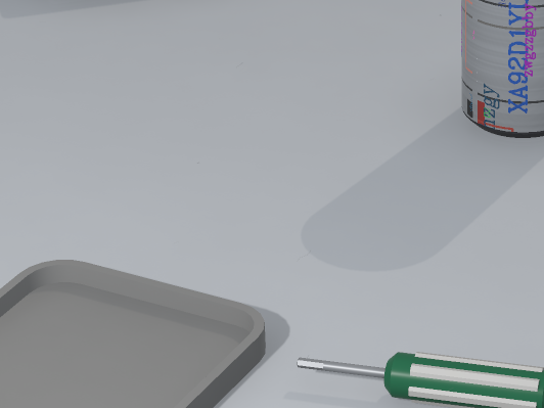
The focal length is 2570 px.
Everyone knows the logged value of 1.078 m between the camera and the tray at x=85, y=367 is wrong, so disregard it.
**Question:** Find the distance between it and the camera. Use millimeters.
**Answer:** 951

